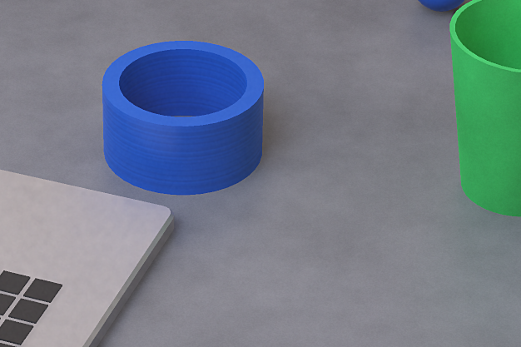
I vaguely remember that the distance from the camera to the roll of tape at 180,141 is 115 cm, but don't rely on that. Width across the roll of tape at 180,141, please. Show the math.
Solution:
Distance ≈ 123.1 cm
Endpoints: (103, 118), (262, 118)
Size in the image = 262 - 103 = 159 px
Focal length ≈ 2100 px
Actual size = distance * size in the image / focal length = 123.1 * 159 / 2100 = 9.3 cm
